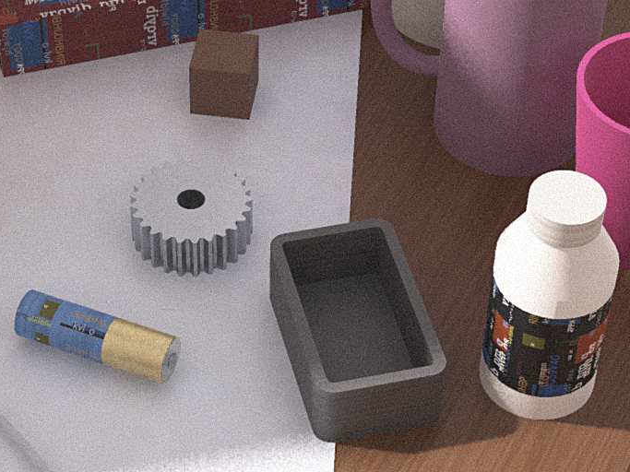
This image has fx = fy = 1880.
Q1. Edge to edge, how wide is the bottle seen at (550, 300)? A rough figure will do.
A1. 0.05 m

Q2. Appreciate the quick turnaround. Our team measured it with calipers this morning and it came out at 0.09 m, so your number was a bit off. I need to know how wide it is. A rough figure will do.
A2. 0.09 m

